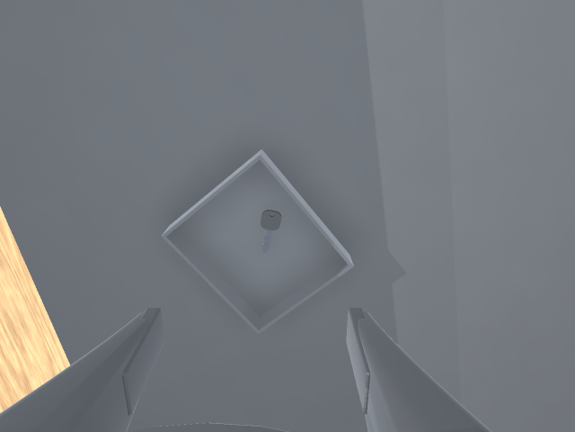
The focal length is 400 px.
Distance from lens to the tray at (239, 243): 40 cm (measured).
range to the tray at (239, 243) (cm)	40
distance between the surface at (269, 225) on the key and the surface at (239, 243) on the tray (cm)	3.7
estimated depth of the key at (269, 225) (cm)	39.1
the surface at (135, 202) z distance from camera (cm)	38.8
